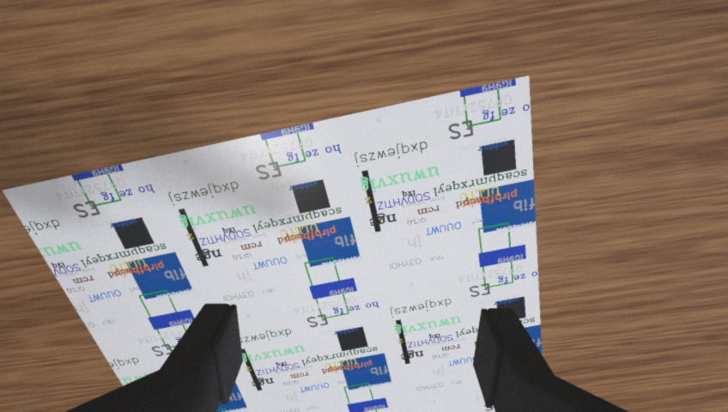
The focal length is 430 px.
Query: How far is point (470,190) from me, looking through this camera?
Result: Its depth is about 177 millimeters.
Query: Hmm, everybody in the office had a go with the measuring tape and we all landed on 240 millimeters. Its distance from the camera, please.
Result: I'll go with the given 240 millimeters.
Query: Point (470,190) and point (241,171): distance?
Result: Straight line: 126 millimeters.
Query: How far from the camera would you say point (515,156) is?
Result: The camera is 232 millimeters from point (515,156).
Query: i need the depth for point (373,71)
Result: Depth: 212 millimeters.
